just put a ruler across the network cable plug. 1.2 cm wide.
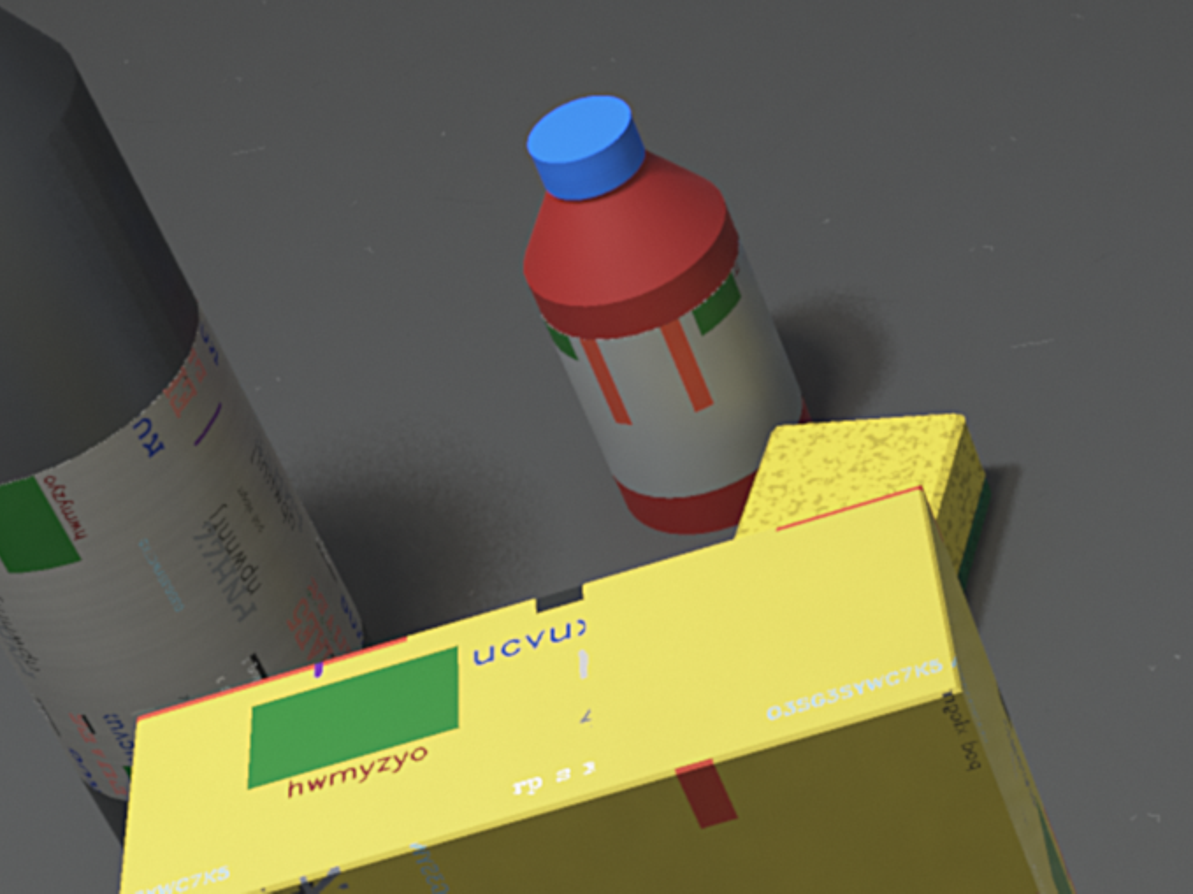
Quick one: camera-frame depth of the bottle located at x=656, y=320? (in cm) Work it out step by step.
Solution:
Real size: about 6.0 cm
Edges: (559, 355), (752, 271)
Apparent size = sqrt((752 - 559)^2 + (355 - 271)^2) = 210 px
Focal length: about 3460 px
Distance from the camera = focal length * real size / apparent size = 3460 * 6.0 / 210 = 98.9 cm
